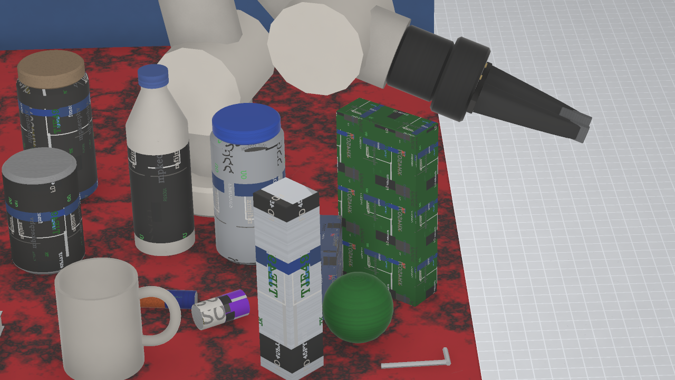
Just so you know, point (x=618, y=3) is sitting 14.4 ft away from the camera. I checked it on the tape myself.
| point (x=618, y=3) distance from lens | 14.4 ft |
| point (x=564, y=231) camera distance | 11.3 ft |
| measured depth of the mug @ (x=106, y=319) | 5.4 ft |
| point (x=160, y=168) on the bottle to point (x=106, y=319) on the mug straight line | 0.8 ft |
